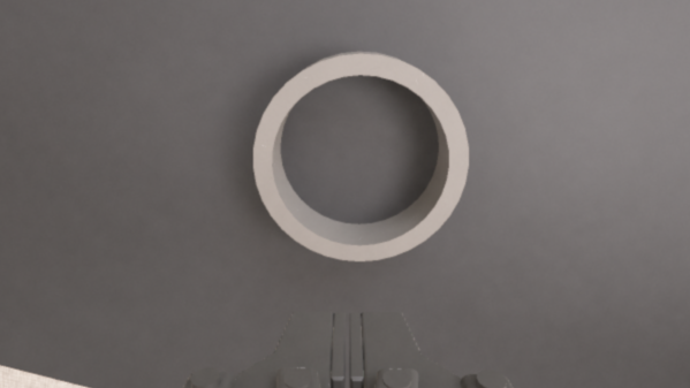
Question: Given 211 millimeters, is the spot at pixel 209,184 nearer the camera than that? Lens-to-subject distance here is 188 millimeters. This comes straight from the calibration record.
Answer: yes

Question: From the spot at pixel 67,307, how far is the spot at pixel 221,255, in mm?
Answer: I get 84 millimeters.

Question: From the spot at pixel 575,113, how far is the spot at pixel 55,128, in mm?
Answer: 212 millimeters

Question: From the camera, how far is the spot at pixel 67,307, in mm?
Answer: That's 211 millimeters.

